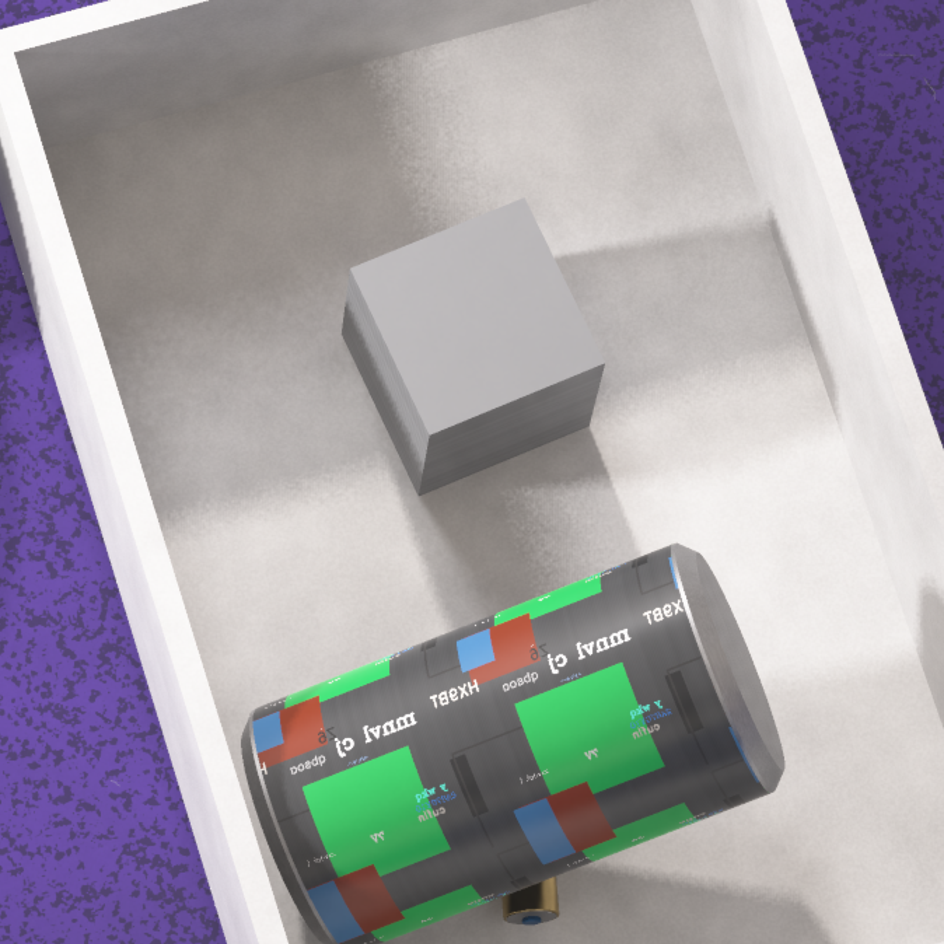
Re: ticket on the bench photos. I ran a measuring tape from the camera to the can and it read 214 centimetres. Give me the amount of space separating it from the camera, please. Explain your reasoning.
Distance = 214.0 cm (given)
No estimate is needed, so the answer is 214.0 cm.
